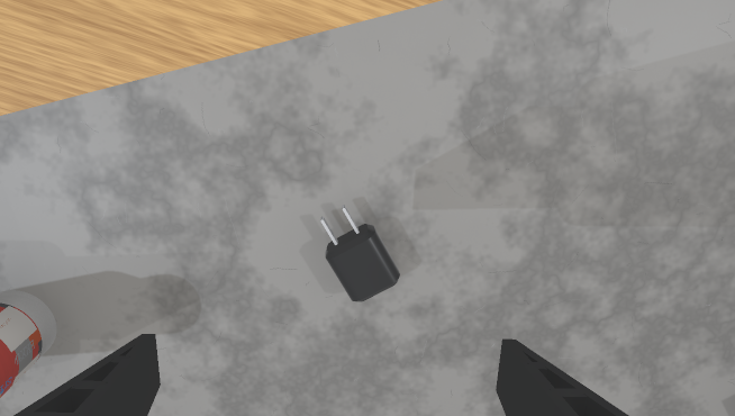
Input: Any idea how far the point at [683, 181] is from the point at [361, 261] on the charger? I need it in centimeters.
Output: 17.6 centimeters
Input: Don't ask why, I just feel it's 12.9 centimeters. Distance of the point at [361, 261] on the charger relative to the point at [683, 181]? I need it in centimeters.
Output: 17.6 centimeters
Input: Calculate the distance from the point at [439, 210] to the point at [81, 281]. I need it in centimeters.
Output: 20.3 centimeters
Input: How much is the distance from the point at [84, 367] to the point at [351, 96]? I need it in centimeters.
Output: 22.1 centimeters
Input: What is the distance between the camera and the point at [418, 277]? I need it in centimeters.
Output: 27.4 centimeters
